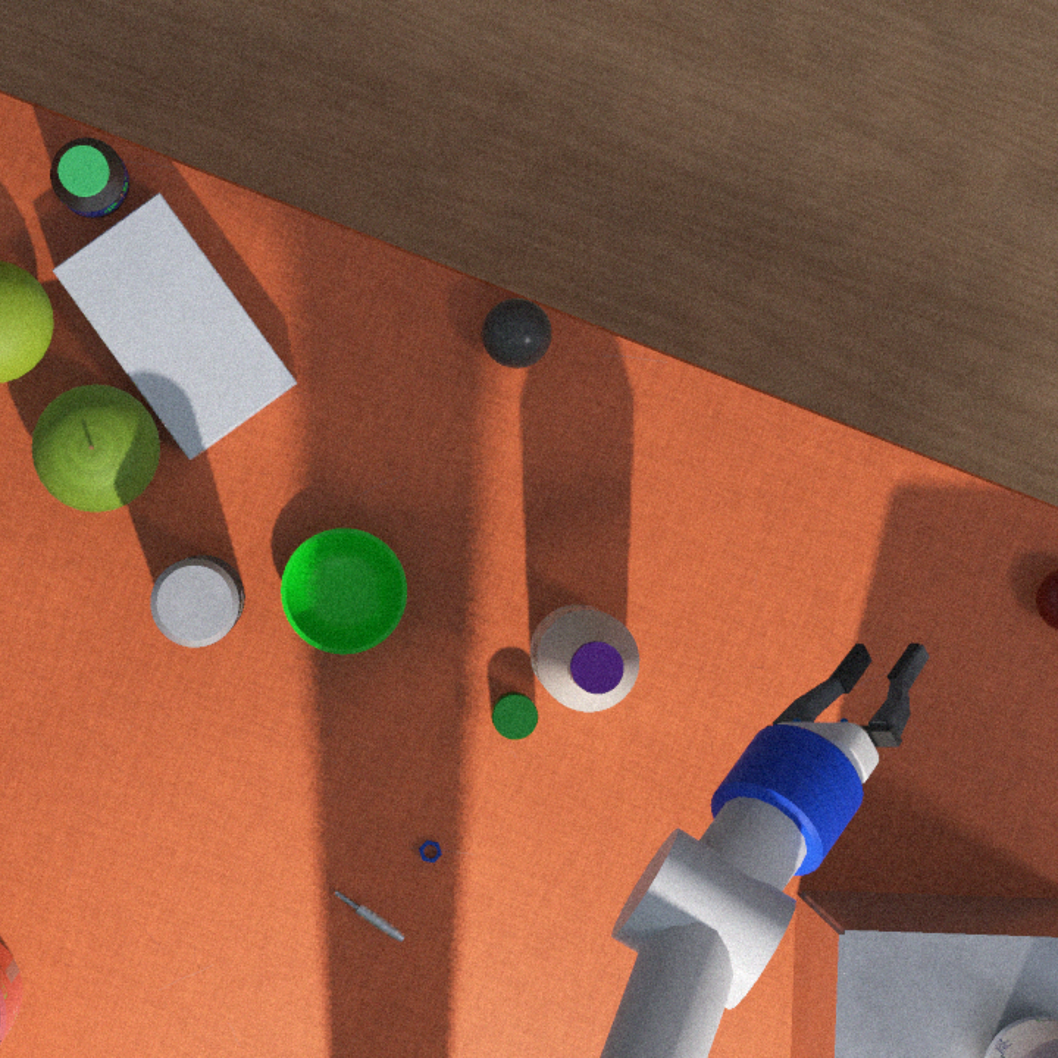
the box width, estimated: 0.3 ft
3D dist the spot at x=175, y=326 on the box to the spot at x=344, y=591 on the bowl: 0.6 ft
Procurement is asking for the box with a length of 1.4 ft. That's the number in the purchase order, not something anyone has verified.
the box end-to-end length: 0.5 ft
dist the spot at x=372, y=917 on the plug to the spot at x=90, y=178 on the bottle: 1.6 ft
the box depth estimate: 8.7 ft
